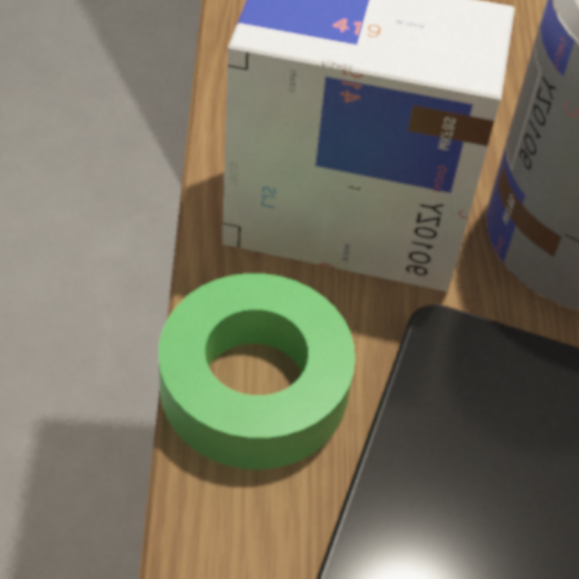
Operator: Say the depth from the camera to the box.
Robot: It's about 14 in away.
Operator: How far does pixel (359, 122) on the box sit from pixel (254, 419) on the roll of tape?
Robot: ~4 in
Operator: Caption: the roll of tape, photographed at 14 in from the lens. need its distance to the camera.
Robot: It's 14 in away.
